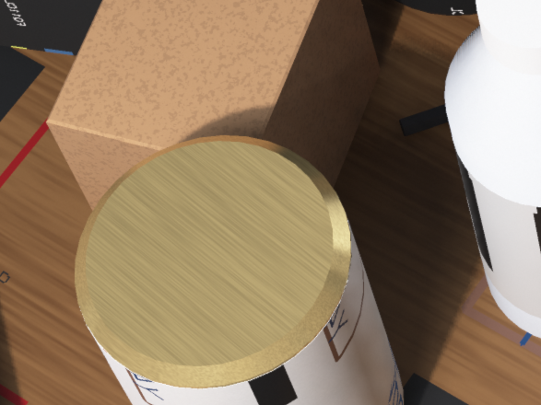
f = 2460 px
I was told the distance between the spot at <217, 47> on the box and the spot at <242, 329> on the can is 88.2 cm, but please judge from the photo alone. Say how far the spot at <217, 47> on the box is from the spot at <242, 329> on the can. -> ~11.4 cm
